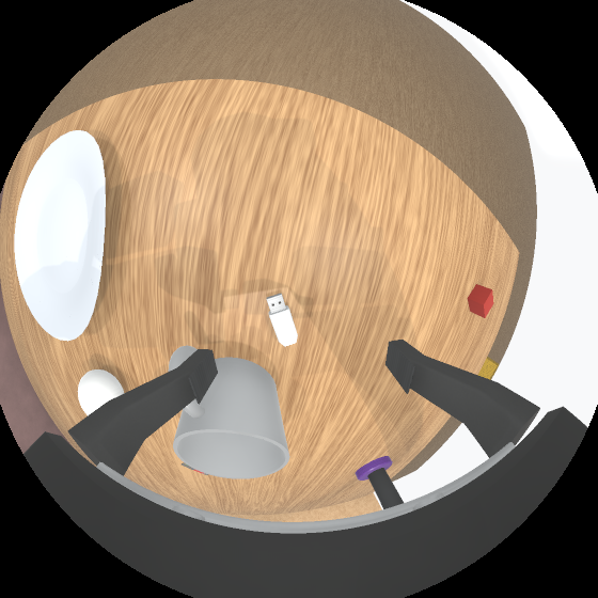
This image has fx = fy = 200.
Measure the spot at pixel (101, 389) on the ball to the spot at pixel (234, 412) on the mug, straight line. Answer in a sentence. The segment joining the spot at pixel (101, 389) on the ball and the spot at pixel (234, 412) on the mug has a length of 5.7 inches.
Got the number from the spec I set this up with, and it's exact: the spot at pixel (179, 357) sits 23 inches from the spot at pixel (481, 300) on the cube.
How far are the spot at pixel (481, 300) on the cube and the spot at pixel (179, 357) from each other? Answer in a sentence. Going straight from the spot at pixel (481, 300) on the cube to the spot at pixel (179, 357) covers 23 inches.
